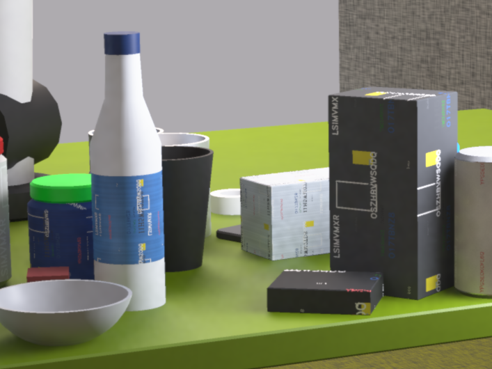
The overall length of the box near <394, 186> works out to 0.18m.
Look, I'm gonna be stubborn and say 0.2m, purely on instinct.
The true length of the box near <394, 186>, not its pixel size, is 0.18m.
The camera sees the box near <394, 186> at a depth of 1.58m.
